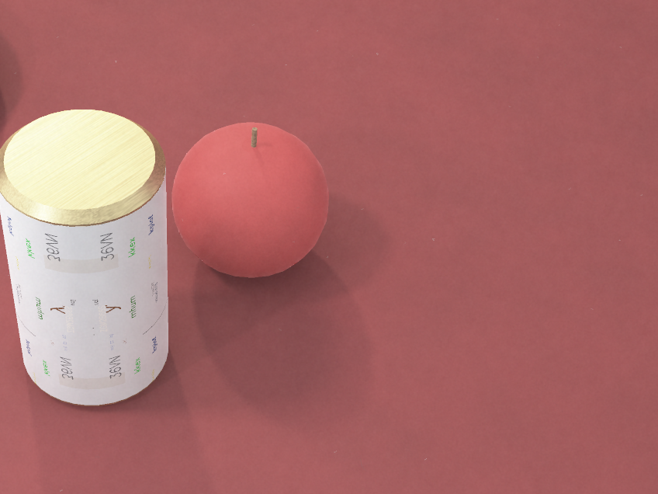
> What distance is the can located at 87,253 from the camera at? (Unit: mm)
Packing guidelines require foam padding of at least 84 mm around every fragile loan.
452 mm
